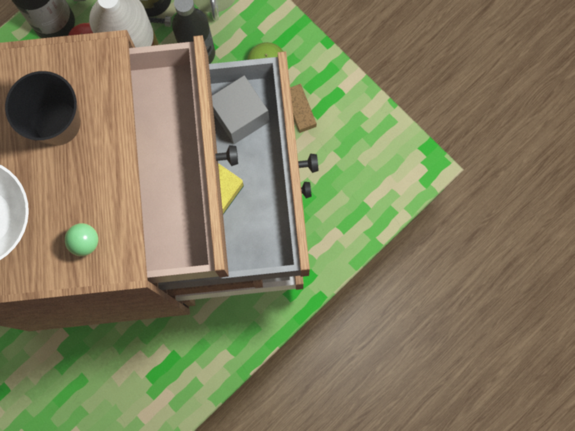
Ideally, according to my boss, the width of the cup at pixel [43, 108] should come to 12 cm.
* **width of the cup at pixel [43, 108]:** 9 cm
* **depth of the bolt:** 173 cm
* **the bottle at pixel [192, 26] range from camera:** 156 cm
